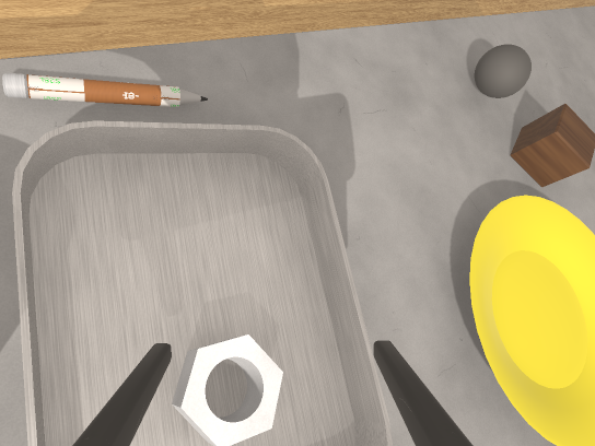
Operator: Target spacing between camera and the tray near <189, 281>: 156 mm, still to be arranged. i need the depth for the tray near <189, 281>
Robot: 189 mm
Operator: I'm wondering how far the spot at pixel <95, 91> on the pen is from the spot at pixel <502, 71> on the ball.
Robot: 284 mm
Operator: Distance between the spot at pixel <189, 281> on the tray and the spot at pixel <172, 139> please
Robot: 67 mm
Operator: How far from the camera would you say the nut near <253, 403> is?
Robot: 172 mm
